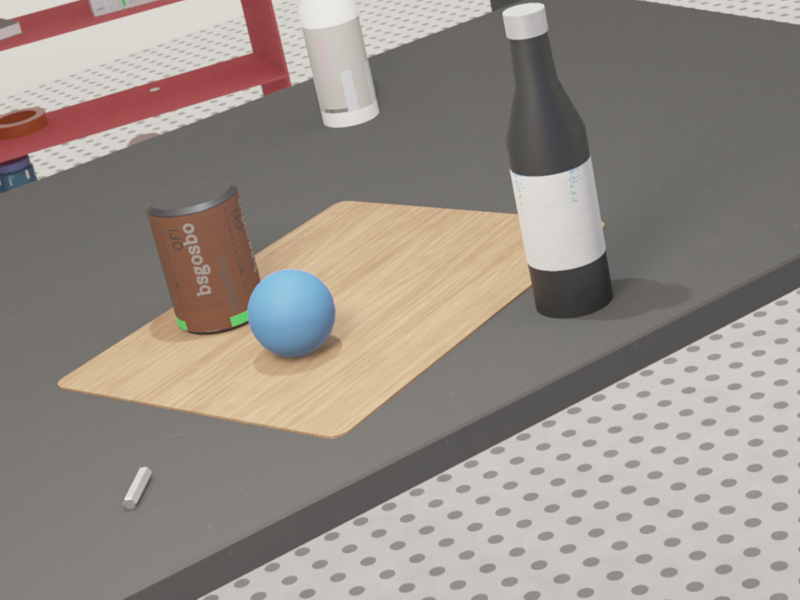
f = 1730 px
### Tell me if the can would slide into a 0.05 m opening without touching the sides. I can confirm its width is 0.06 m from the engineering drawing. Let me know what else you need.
Nope

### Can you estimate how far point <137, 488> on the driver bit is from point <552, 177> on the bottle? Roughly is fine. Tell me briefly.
I get 0.3 m.

